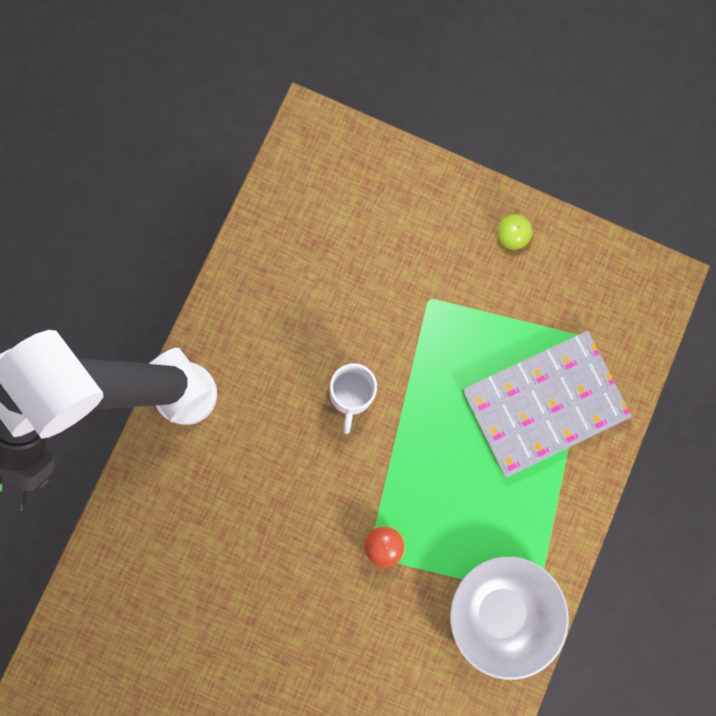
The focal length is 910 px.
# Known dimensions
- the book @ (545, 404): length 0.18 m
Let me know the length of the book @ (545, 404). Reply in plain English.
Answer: The longest visible dimension of the book @ (545, 404) is 0.18 m.
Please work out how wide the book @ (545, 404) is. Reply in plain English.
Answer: Width-wise, the book @ (545, 404) comes in at 0.12 m.
